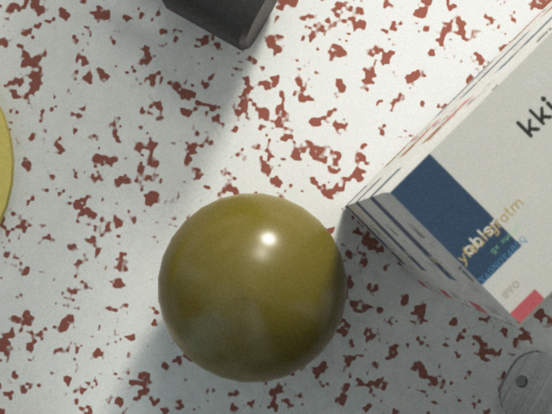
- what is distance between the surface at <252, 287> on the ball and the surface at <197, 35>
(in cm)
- 9.9 cm
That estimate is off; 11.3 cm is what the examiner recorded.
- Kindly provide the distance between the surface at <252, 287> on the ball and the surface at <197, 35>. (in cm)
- 11.3 cm
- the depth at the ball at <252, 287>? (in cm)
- 37.9 cm
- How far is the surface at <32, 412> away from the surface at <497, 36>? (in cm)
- 22.1 cm
